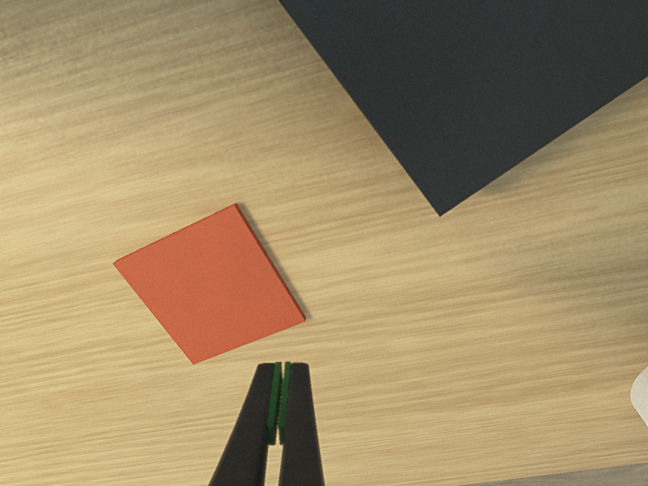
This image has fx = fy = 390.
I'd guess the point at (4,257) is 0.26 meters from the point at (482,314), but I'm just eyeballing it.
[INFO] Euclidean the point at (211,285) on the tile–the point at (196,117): 0.08 meters
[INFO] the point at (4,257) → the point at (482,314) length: 0.23 meters
